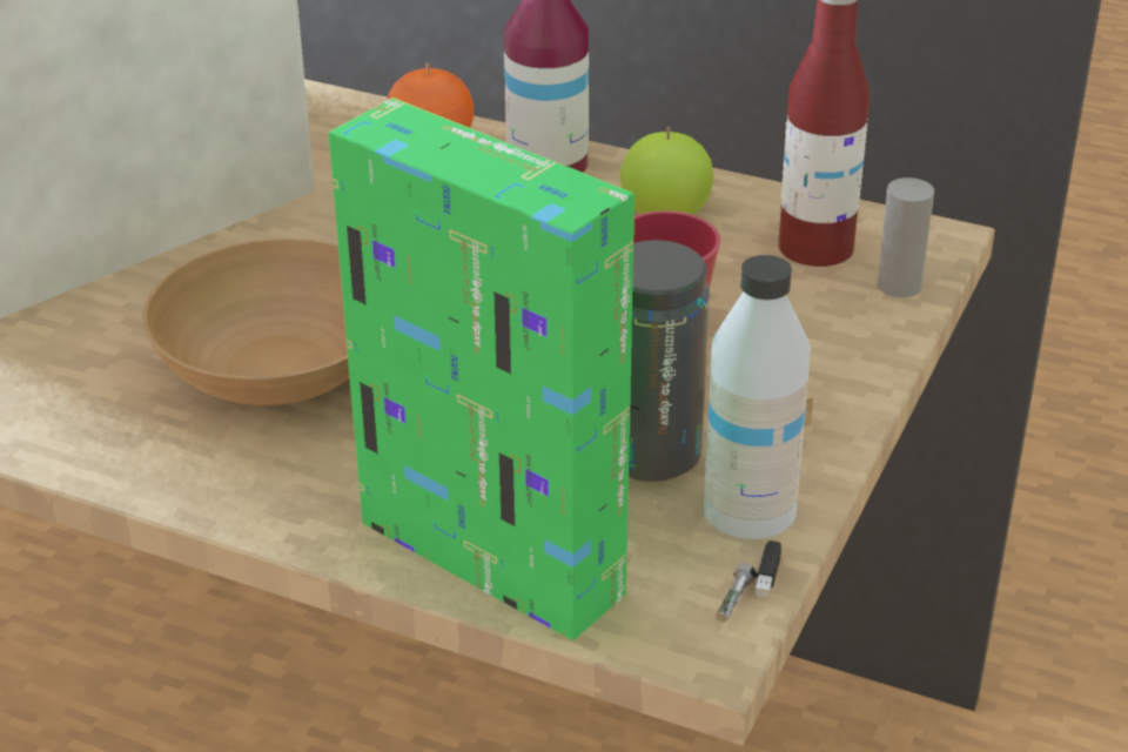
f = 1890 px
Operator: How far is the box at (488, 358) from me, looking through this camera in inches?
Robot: 41.8 inches
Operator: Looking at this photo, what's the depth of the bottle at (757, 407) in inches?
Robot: 45.3 inches
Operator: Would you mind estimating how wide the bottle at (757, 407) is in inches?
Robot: 2.3 inches
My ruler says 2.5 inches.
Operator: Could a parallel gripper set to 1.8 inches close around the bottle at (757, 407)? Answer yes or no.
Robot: No
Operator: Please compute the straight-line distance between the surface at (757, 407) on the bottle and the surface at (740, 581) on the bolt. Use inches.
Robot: 4.6 inches
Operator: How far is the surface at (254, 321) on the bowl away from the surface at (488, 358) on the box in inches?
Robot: 16.5 inches
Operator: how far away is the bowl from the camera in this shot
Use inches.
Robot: 59.3 inches
